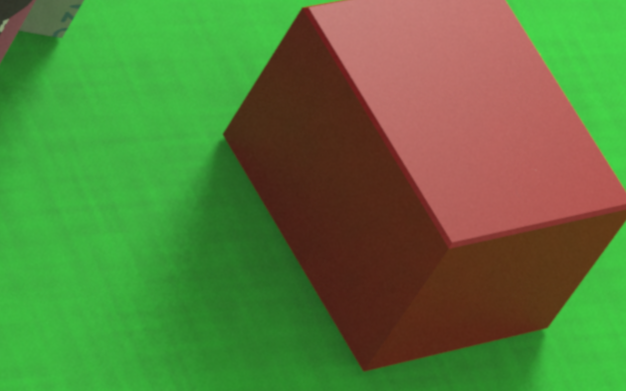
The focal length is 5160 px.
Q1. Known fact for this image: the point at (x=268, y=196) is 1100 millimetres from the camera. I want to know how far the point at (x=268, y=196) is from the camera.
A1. 1100 millimetres

